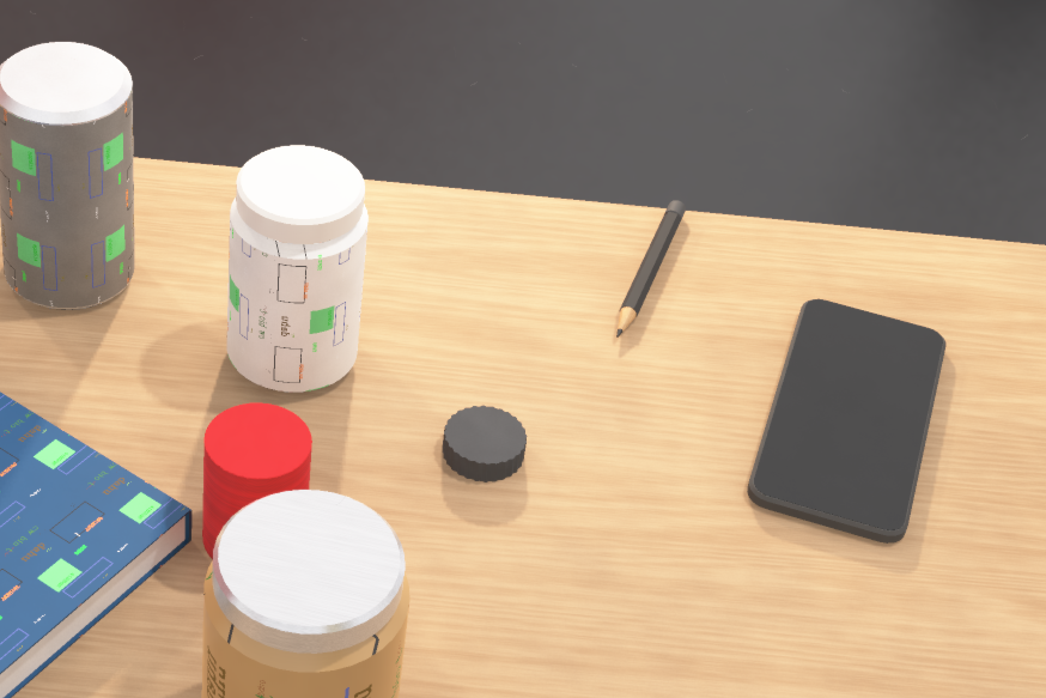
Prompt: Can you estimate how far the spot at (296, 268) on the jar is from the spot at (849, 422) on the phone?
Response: 283 mm

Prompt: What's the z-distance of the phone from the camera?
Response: 1008 mm

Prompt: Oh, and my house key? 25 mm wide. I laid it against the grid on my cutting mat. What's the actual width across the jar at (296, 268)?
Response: 63 mm

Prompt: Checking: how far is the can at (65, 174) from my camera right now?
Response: 978 mm

